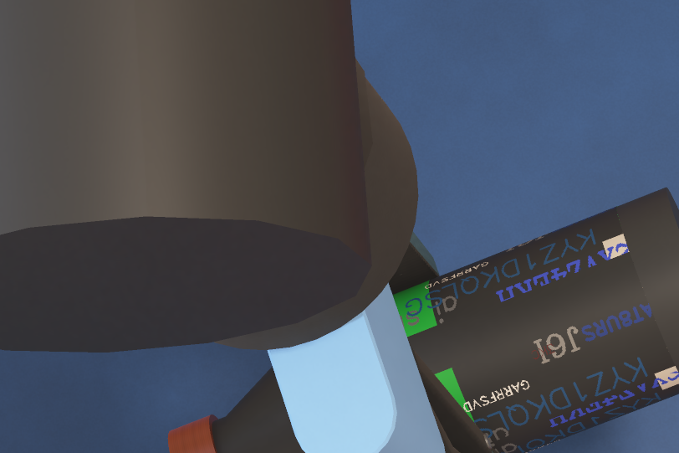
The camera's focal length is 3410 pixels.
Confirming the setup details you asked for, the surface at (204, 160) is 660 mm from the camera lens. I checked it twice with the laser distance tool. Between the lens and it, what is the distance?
660 mm
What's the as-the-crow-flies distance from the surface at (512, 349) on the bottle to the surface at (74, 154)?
approx. 340 mm
